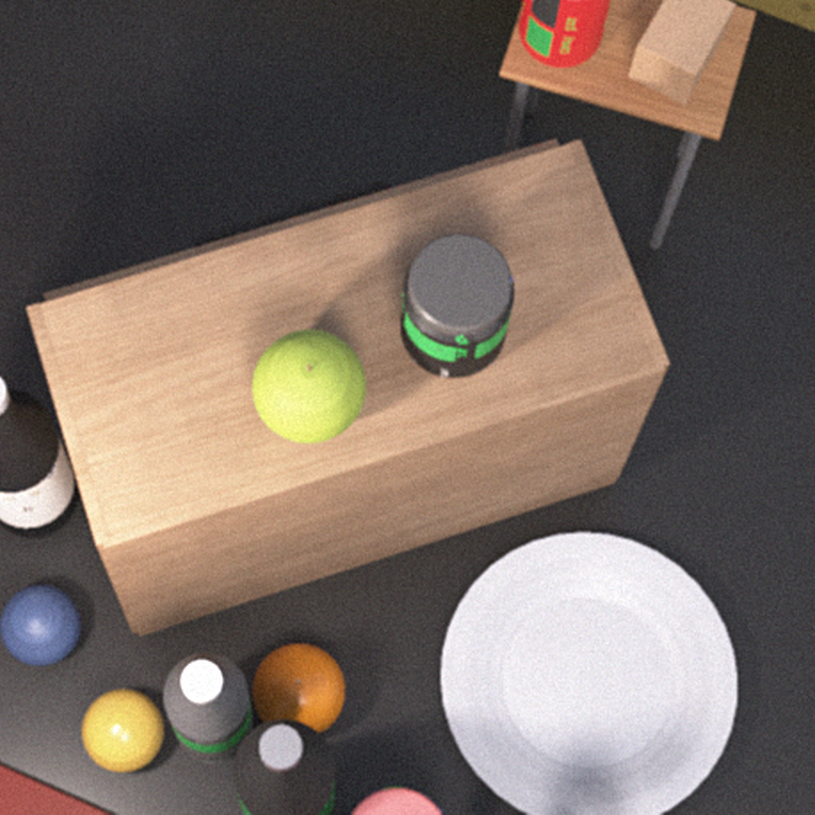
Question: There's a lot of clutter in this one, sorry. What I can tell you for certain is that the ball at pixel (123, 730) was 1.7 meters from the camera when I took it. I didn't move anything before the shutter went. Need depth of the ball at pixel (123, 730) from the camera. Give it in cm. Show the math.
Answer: Distance = 170.0 cm, as given
There's nothing to calculate: the depth is 170.0 cm.
